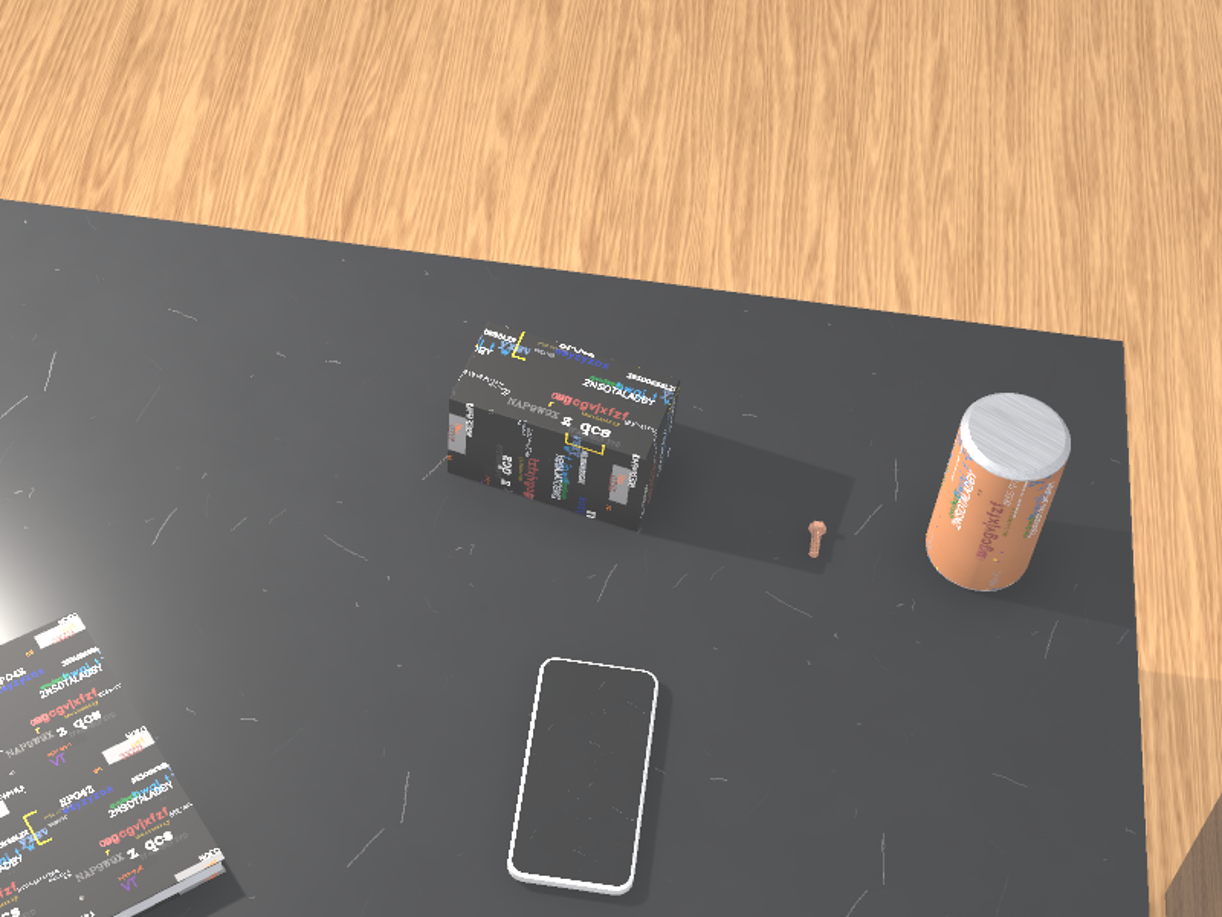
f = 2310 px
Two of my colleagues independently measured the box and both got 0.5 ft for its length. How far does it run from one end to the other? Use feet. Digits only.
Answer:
0.5
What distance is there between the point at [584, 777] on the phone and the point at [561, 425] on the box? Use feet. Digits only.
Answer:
0.8
